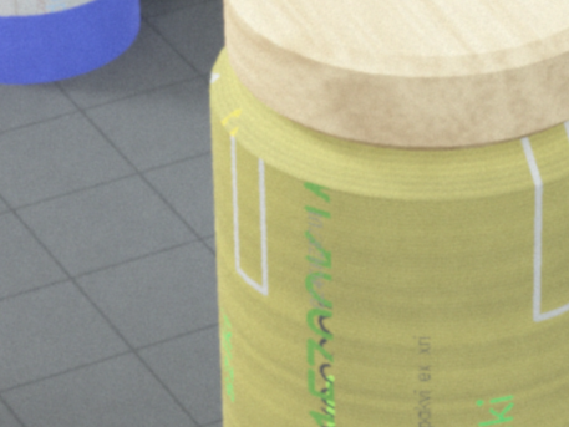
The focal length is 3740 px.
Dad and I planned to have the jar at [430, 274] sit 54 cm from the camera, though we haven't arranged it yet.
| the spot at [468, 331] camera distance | 52.1 cm |
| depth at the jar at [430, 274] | 51.5 cm |
